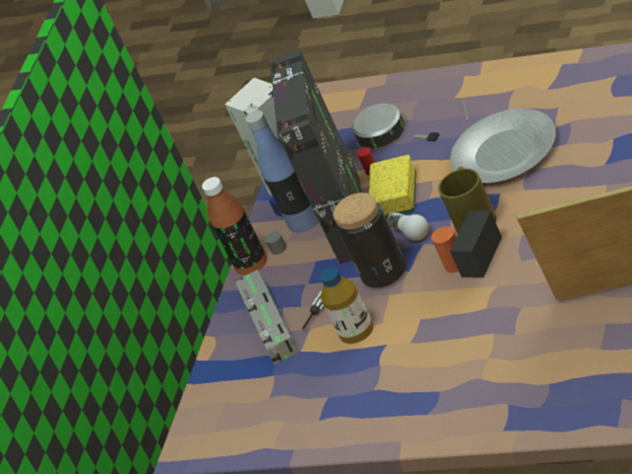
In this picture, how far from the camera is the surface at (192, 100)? ~6.25 m.
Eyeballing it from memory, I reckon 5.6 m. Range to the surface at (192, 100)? ~6.25 m.
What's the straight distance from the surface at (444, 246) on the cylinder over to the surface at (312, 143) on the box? ~0.26 m.
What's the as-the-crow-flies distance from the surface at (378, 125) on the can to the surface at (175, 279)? ~0.58 m.
